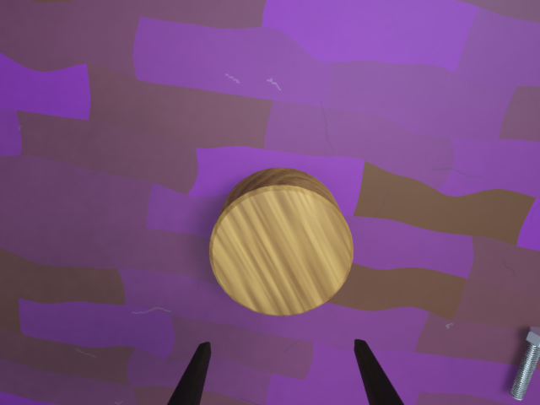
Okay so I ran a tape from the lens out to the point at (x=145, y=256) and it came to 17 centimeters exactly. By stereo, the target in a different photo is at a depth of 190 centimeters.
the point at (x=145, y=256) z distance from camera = 17 centimeters
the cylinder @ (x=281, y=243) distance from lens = 13 centimeters
